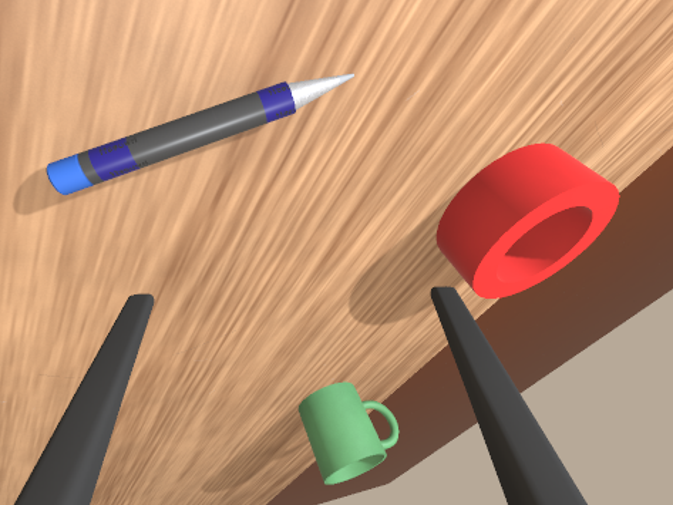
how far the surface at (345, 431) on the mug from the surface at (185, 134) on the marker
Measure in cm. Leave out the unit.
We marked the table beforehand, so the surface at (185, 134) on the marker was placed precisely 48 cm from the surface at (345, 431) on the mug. 48
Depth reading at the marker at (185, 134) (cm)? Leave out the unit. 21.7
